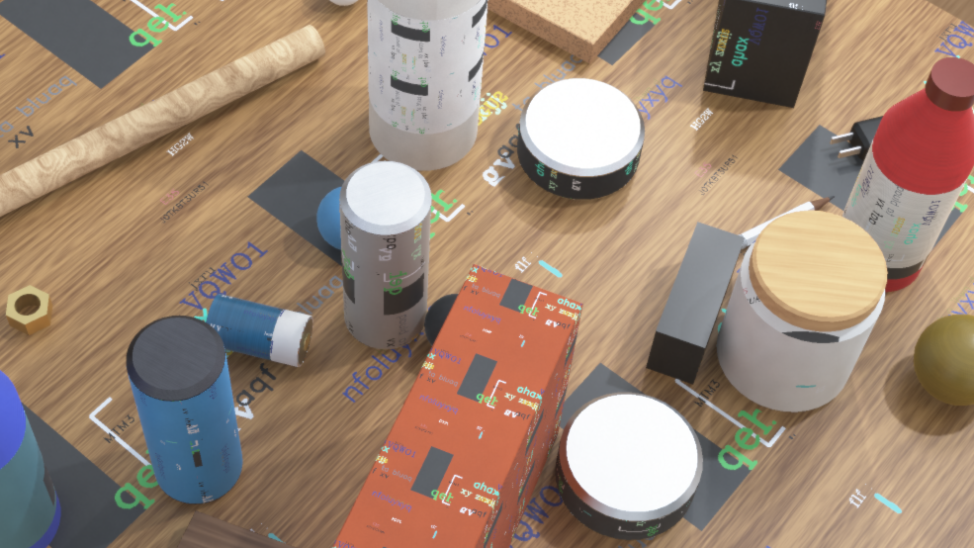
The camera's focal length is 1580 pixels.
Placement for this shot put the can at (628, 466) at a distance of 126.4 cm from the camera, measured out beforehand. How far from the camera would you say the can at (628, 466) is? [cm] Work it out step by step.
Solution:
Distance ≈ 126.4 cm (given)
So the depth is 126.4 cm.
